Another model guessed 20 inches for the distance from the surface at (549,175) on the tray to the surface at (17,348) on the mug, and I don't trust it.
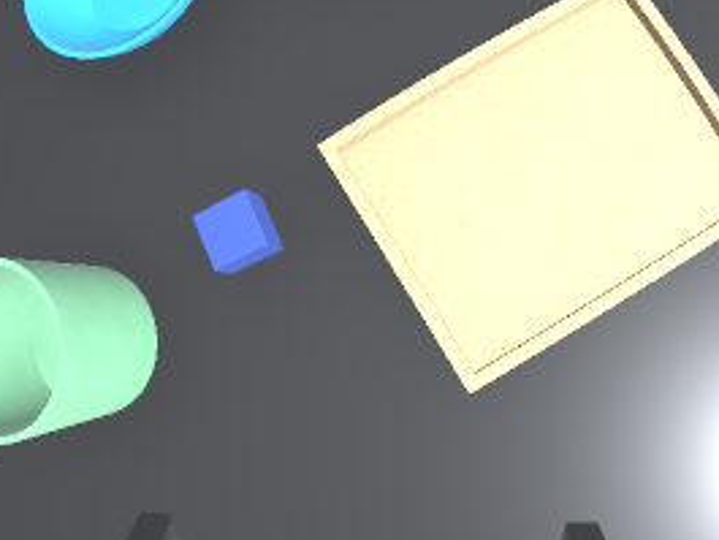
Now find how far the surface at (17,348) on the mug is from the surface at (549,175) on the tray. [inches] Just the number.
11

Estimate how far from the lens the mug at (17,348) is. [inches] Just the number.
13

